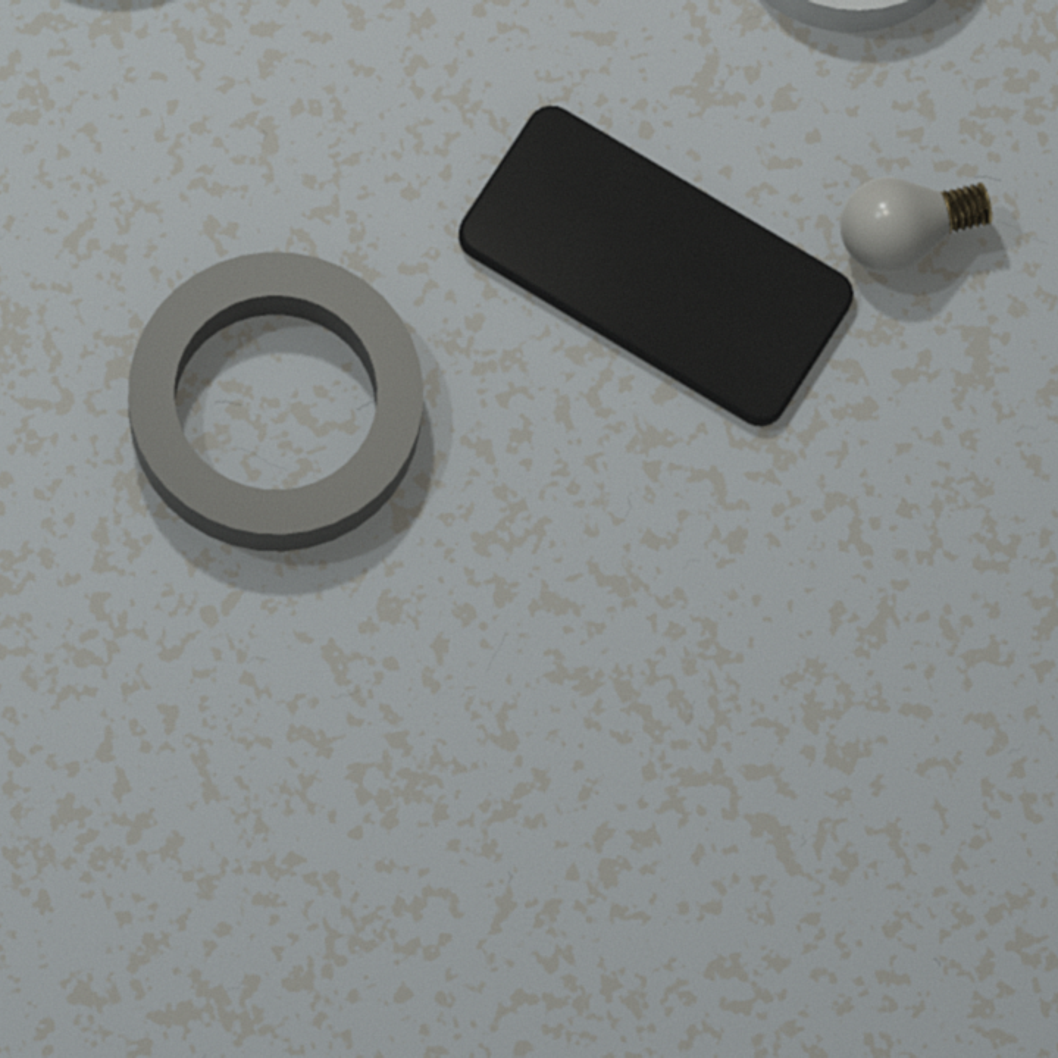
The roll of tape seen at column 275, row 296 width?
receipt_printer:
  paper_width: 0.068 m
0.11 m
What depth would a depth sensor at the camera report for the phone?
2.2 m
